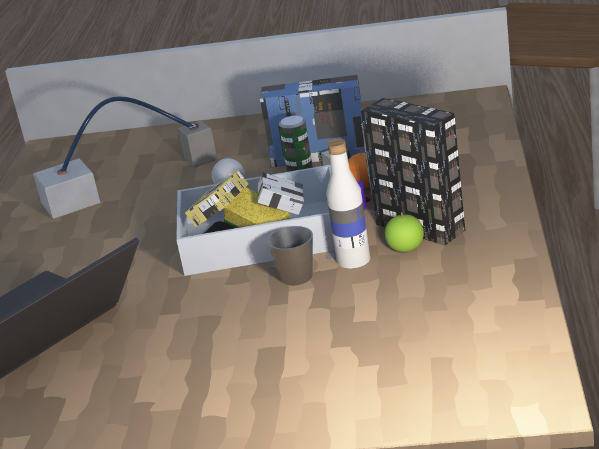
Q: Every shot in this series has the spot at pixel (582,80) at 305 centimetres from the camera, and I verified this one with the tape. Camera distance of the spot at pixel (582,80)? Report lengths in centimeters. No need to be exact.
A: 305 centimetres
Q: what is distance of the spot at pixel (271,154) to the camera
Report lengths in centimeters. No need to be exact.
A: ~181 centimetres
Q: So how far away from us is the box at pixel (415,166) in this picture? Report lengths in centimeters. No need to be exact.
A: ~152 centimetres
